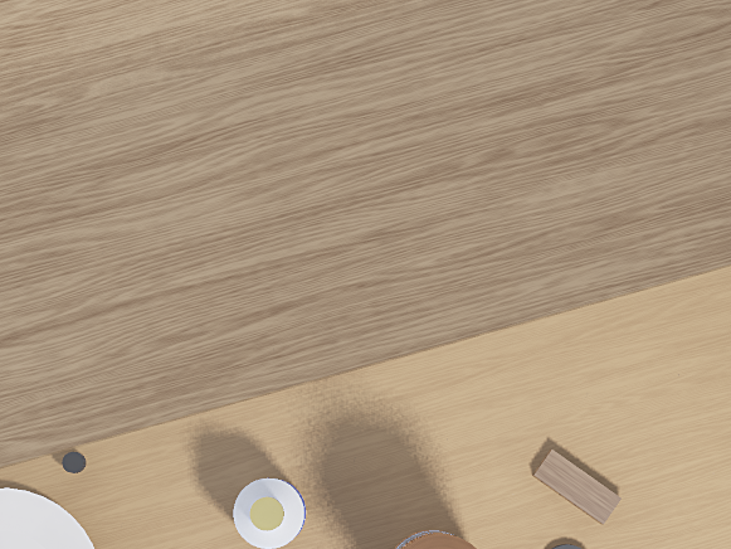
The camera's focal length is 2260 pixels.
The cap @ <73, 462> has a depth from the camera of 2.11 m.
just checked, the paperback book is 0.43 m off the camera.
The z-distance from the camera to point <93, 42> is 3.13 m.
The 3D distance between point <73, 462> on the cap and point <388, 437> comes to 0.3 m.
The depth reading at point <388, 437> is 2.14 m.
